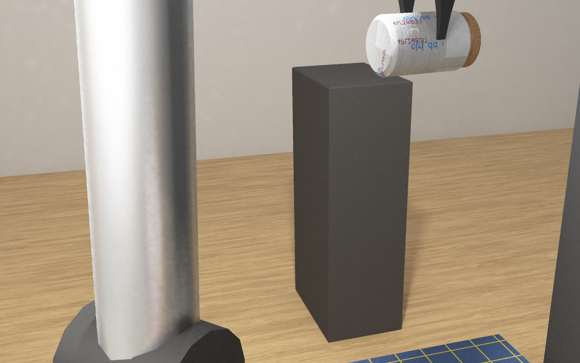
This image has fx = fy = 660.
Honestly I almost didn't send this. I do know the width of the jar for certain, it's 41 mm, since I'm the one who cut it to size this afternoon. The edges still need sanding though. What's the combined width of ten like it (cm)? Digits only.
41
